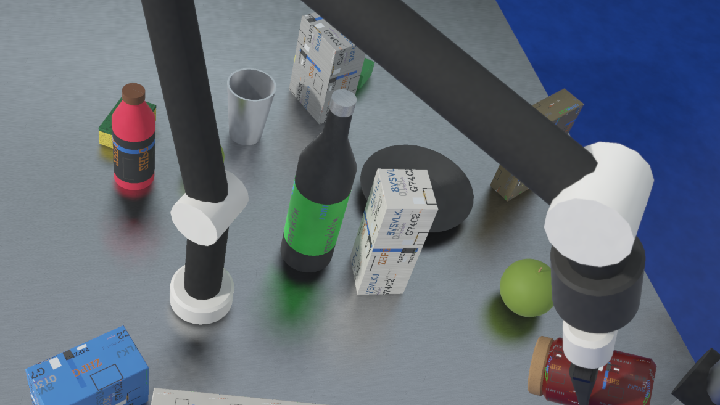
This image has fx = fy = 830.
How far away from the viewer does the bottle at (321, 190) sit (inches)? 41 inches
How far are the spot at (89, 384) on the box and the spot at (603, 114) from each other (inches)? 77.5 inches
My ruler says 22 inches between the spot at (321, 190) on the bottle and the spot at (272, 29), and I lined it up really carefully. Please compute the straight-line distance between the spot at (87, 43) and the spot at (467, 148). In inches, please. 25.8 inches
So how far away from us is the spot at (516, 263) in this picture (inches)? 45.4 inches
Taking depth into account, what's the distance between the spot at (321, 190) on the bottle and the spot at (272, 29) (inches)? 22 inches
